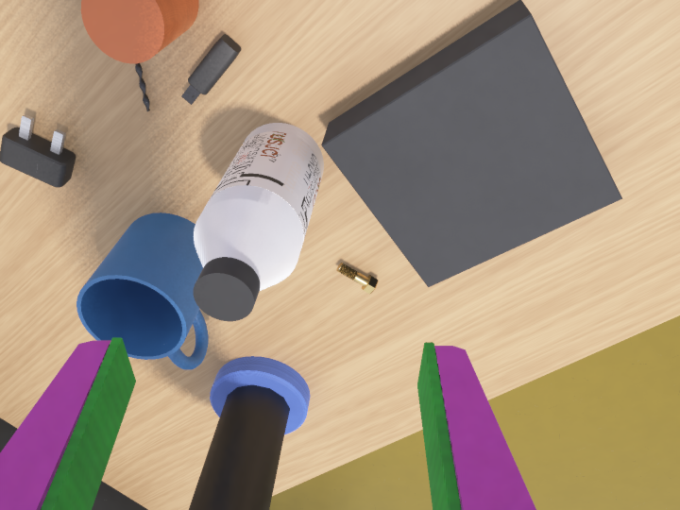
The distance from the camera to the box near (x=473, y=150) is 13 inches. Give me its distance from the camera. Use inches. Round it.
13 inches
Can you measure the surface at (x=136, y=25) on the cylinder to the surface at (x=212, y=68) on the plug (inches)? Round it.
about 2 inches
